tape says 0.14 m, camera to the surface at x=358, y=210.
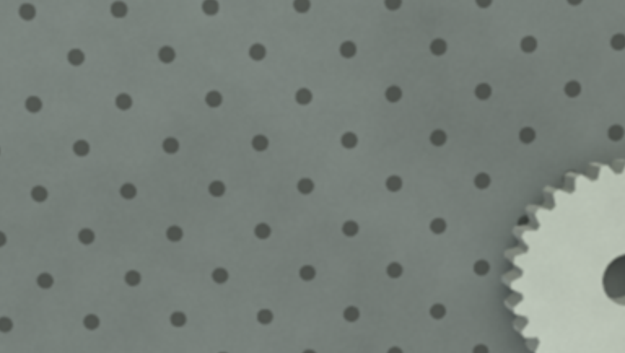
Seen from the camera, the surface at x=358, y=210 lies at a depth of 0.14 m.
